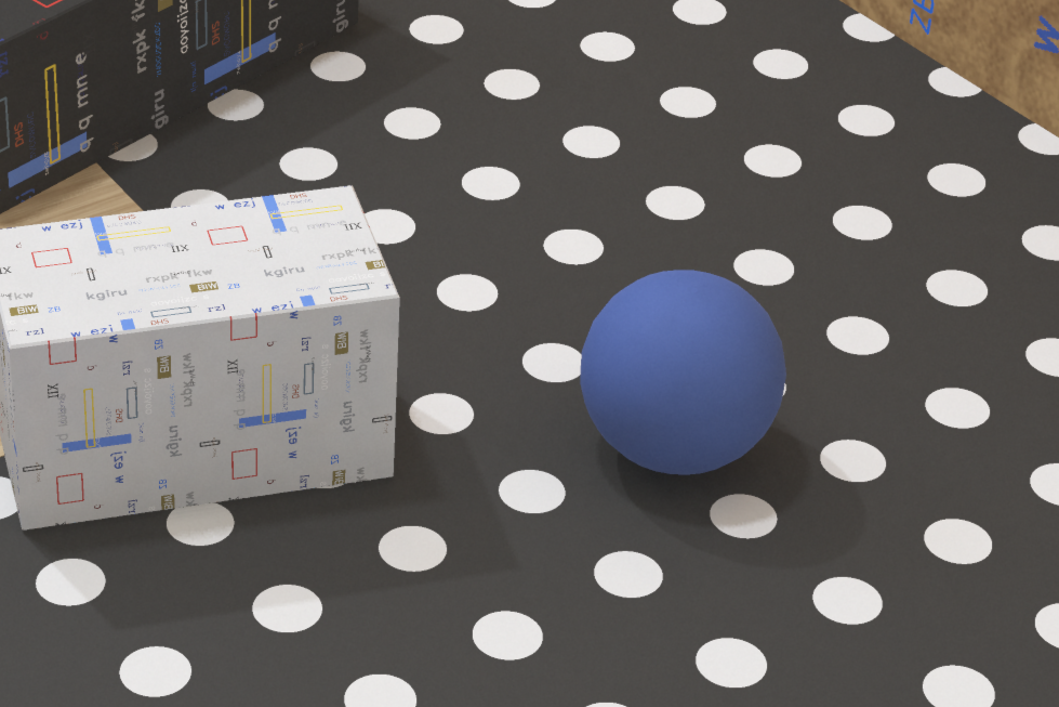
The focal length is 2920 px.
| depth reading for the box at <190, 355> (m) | 0.906 |
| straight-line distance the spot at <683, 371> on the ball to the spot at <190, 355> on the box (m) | 0.155 |
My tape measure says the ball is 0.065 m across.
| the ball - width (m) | 0.065 |
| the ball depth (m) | 0.92 |
